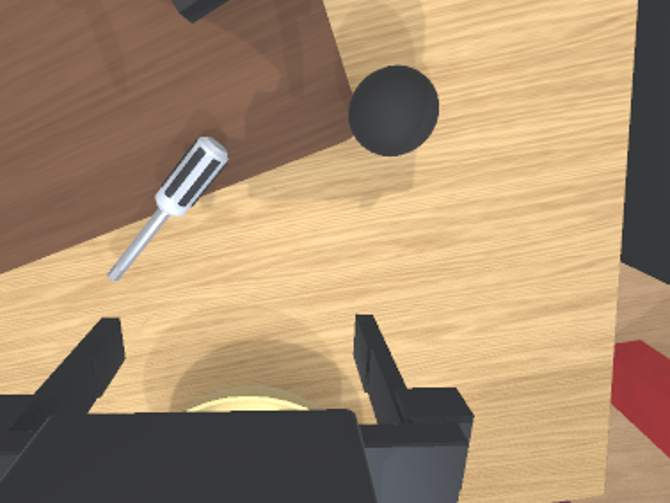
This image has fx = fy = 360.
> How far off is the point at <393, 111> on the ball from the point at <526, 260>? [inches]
5.7 inches
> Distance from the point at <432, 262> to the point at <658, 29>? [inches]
20.8 inches
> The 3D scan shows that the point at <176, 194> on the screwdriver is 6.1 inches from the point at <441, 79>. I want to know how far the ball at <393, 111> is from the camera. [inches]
6.1 inches
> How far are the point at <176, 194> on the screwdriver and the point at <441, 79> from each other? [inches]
6.1 inches
